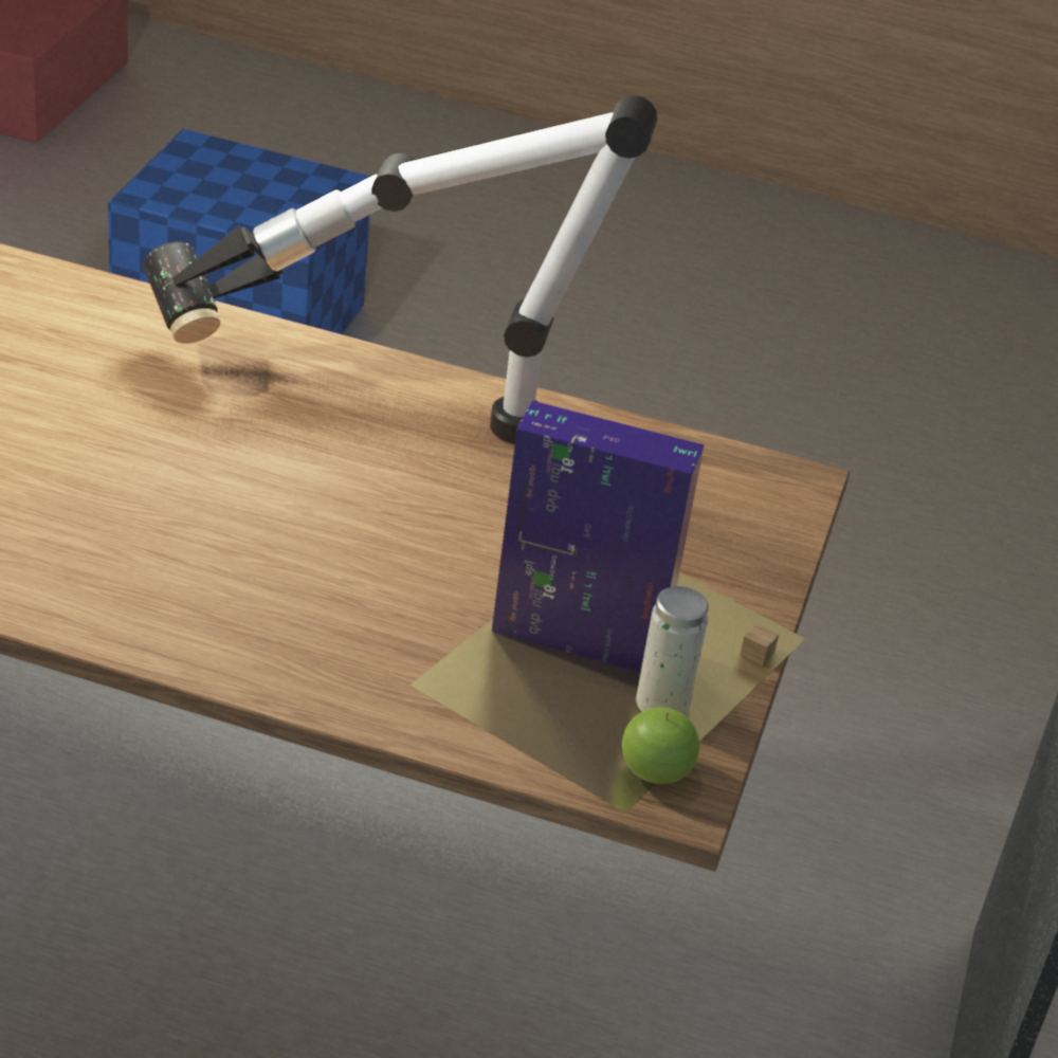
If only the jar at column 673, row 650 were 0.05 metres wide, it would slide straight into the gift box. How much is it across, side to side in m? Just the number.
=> 0.06
